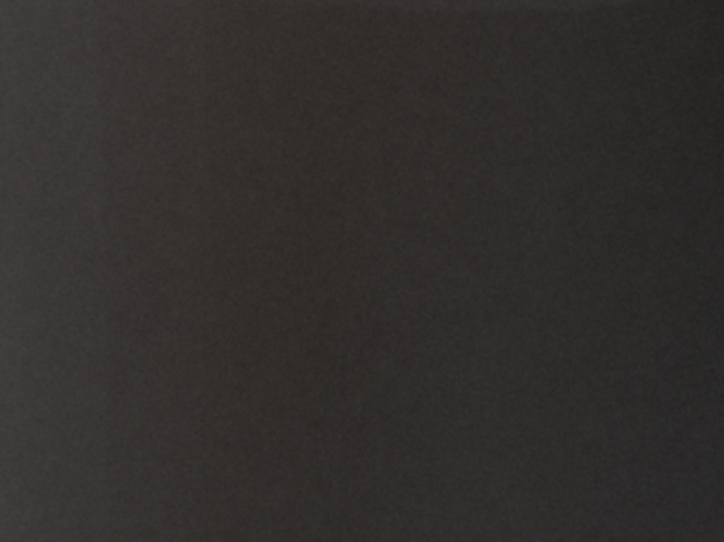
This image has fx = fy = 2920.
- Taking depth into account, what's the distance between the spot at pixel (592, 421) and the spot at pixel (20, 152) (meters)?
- 0.043 m
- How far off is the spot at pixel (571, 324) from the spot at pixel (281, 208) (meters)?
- 0.021 m
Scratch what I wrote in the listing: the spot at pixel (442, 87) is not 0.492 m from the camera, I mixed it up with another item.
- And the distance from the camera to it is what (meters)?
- 0.181 m
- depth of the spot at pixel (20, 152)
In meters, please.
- 0.197 m
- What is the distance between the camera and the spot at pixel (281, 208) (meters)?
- 0.189 m
